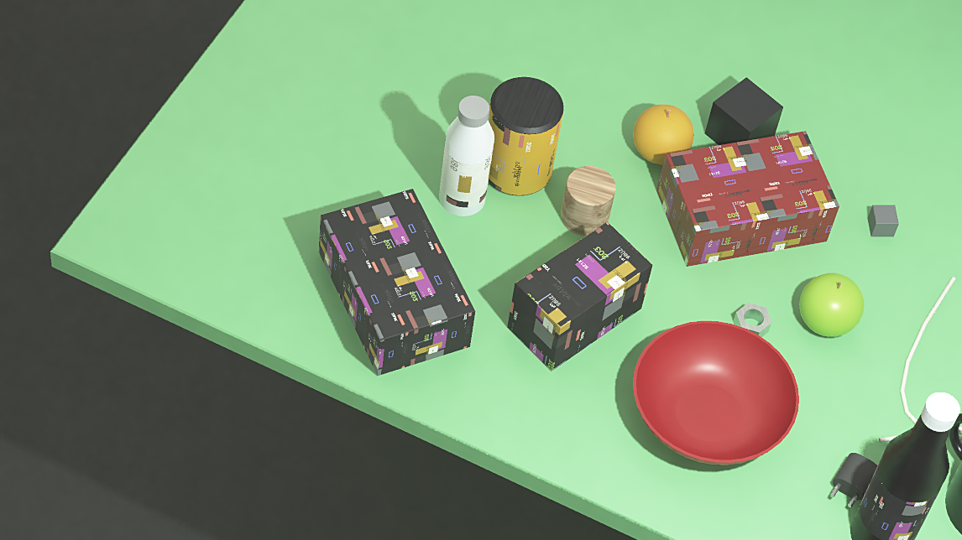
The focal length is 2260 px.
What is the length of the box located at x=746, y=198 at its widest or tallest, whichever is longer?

About 0.6 ft.

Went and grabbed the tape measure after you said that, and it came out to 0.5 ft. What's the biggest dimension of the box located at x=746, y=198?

It's 0.5 ft, as stated.

